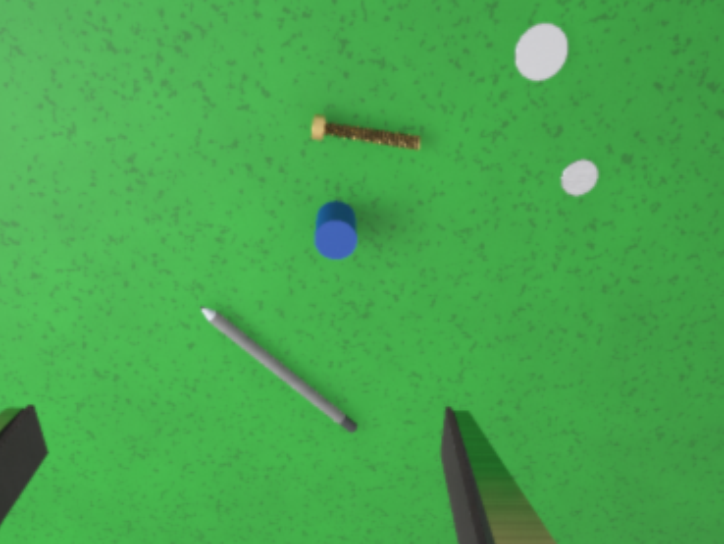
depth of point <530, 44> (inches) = 11.5
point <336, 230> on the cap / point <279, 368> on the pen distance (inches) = 4.4
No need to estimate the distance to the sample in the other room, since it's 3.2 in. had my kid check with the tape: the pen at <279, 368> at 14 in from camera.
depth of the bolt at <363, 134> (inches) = 11.5
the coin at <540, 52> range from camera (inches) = 11.2
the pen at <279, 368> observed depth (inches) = 14
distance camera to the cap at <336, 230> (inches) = 11.5
